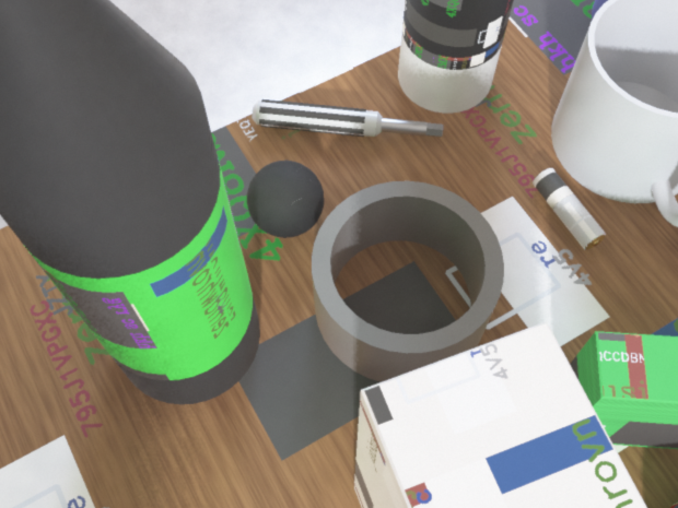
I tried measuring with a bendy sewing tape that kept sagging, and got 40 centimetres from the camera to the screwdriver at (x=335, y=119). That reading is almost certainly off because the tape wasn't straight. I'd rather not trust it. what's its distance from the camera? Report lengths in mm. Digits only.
459
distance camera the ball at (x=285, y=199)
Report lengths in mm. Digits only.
405
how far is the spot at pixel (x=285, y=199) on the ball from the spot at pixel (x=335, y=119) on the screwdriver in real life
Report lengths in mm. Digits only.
79
